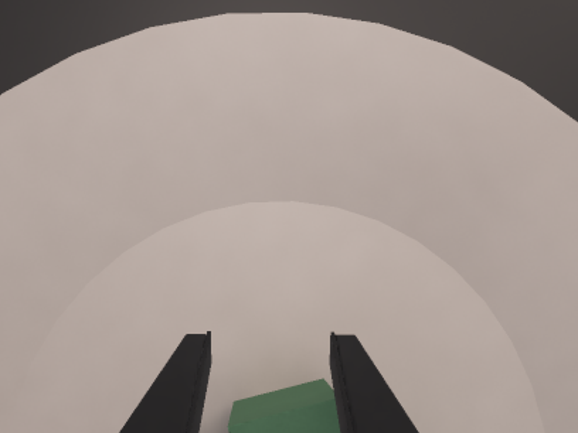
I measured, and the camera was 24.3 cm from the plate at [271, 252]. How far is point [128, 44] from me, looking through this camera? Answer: around 23.5 cm
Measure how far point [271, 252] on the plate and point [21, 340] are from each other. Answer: around 9.9 cm
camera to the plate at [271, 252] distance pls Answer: 24.3 cm
